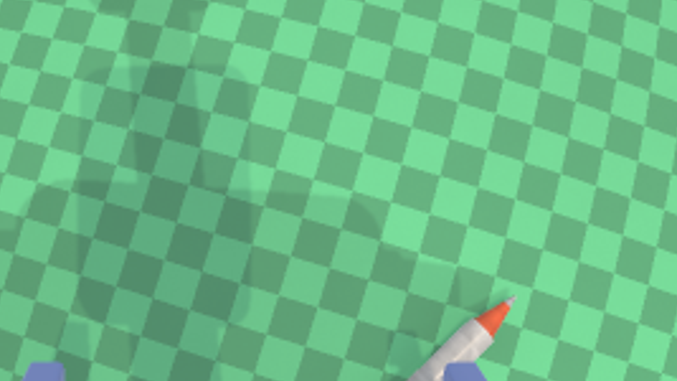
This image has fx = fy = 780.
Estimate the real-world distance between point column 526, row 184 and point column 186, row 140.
About 8 cm.
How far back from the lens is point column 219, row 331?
About 17 cm.
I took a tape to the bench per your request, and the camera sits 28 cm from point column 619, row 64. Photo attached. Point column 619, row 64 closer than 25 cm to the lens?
No.
